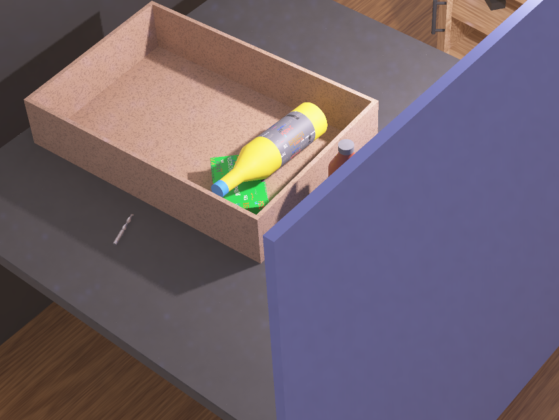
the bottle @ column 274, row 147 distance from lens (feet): 8.1
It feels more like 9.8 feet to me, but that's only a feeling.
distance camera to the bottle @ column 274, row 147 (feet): 8.1
